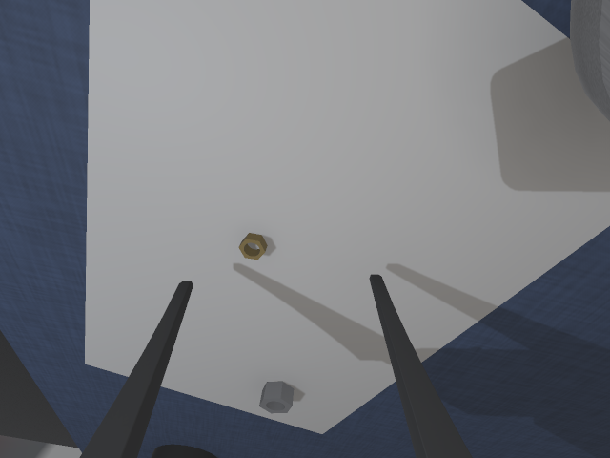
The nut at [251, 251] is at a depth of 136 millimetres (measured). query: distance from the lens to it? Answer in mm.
136 millimetres
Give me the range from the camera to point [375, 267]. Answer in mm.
140 millimetres
